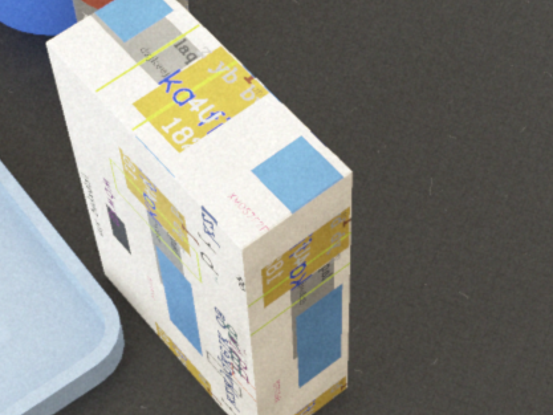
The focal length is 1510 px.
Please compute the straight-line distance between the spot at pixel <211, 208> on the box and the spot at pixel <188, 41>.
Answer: roughly 9.1 cm
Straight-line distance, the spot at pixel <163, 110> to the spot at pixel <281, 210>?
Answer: About 7.4 cm, straight-line.
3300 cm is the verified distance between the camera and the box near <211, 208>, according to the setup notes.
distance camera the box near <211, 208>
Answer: I think there's been a mix-up: it looks like 63.7 cm, not 3300 cm.
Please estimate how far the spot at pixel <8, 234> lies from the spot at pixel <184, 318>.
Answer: I get 16 cm.
